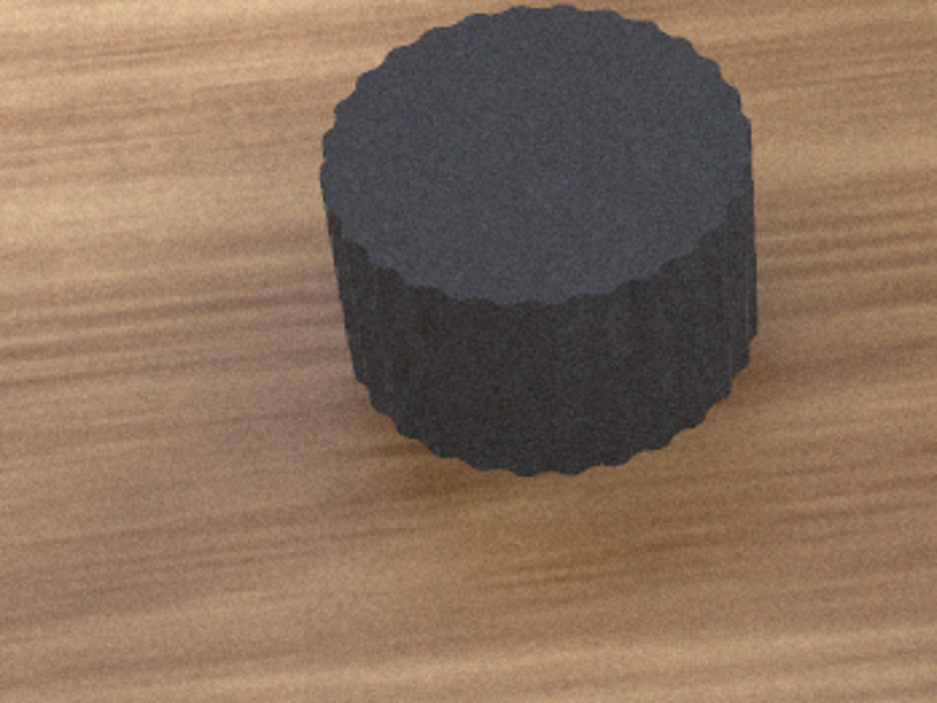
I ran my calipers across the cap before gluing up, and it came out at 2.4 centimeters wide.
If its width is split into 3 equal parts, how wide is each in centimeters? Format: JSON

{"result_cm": 0.8}

